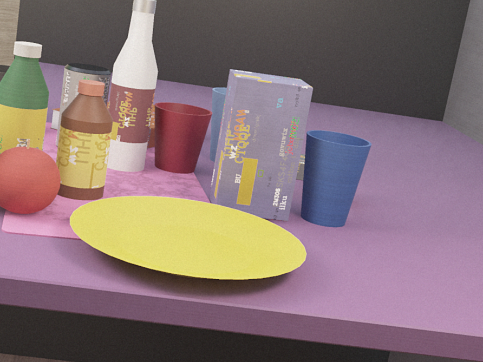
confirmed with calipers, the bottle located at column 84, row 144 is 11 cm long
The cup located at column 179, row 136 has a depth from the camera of 91 cm.
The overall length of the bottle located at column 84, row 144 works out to 11 cm.
